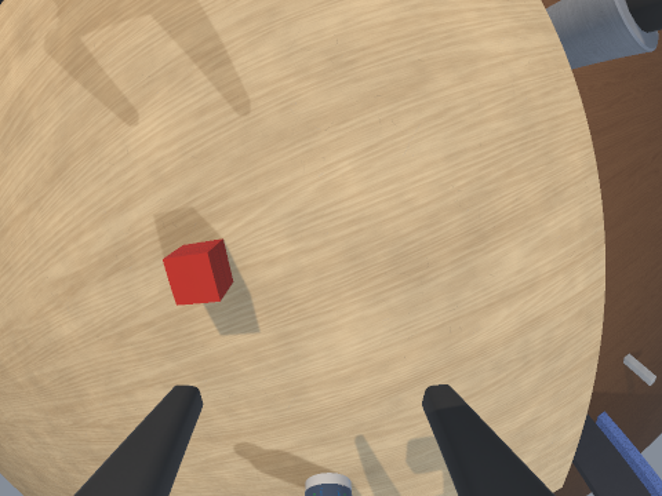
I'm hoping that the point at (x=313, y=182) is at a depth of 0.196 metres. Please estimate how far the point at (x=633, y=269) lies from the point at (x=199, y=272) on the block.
Approximately 1.966 metres.
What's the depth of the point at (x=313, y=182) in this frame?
Approximately 0.195 metres.
